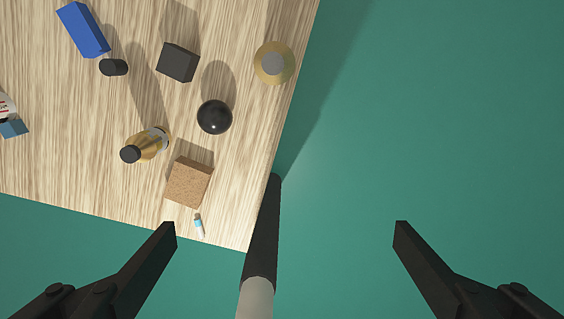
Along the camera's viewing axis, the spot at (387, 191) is 1.304m out.
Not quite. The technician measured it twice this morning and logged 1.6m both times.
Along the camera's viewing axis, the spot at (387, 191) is 1.6m out.
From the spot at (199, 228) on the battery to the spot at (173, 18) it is 0.526m.
